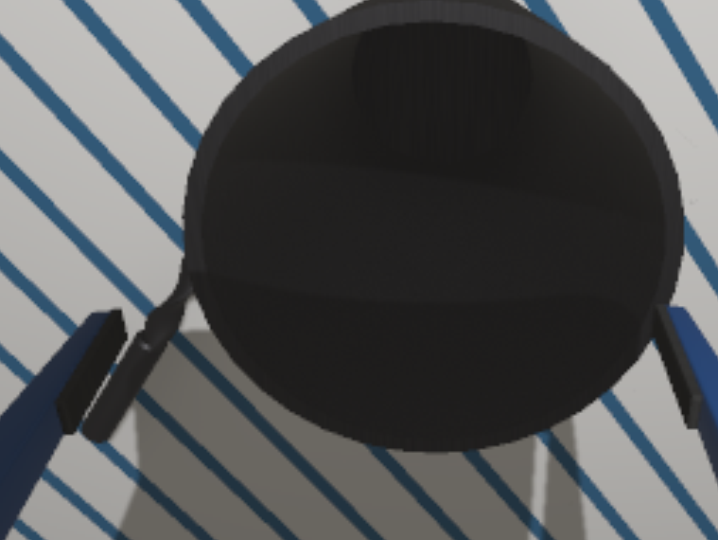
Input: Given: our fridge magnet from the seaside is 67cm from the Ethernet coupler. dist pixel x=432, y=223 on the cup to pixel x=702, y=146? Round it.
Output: 9cm or so.
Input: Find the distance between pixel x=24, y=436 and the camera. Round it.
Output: It's roughly 12cm from the lens.
